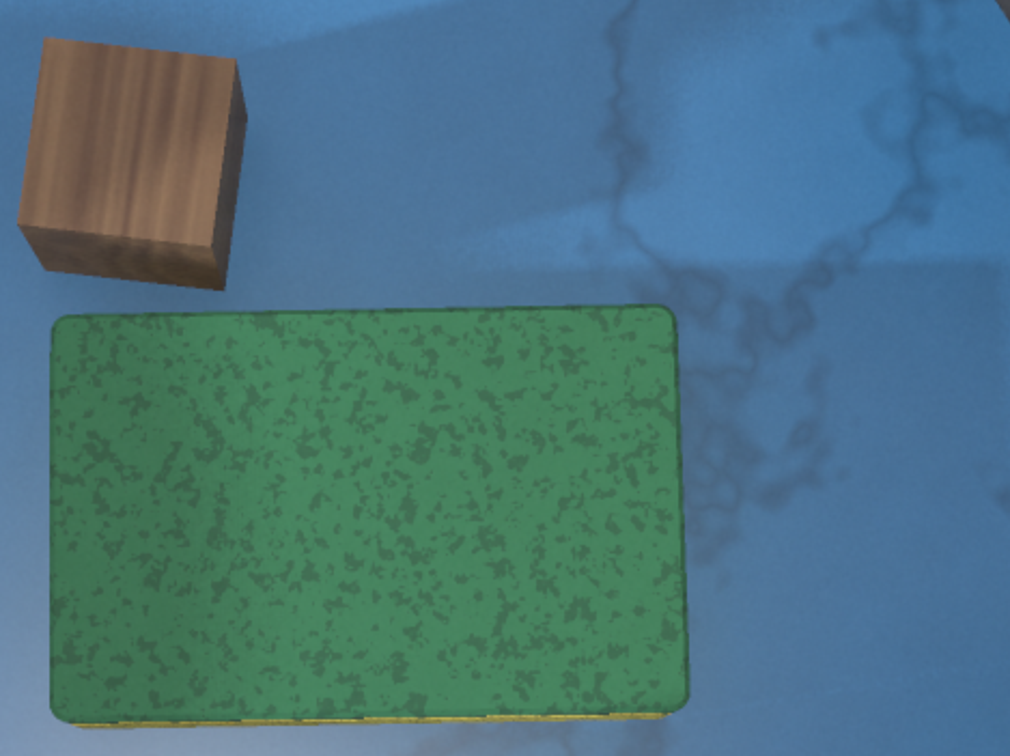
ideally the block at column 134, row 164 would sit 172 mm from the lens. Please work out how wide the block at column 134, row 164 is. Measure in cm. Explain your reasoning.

Distance ≈ 40.6 cm
Edges: (28, 150), (237, 176)
Span in pixels = √((237 − 28)² + (176 − 150)²) = 211 px
Focal length ≈ 2400 px
Actual span = distance × span in pixels ÷ focal length = 40.6 × 211 ÷ 2400 = 3.6 cm
